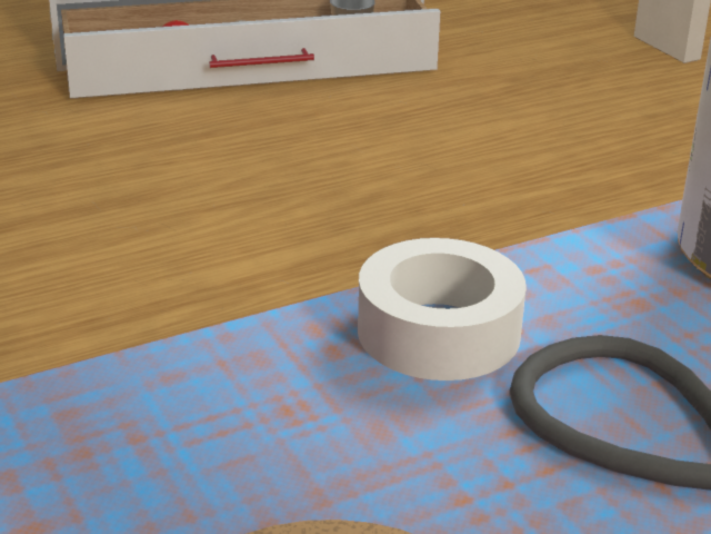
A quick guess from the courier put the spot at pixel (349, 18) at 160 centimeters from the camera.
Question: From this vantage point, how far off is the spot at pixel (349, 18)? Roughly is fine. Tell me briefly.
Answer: About 205 centimeters.

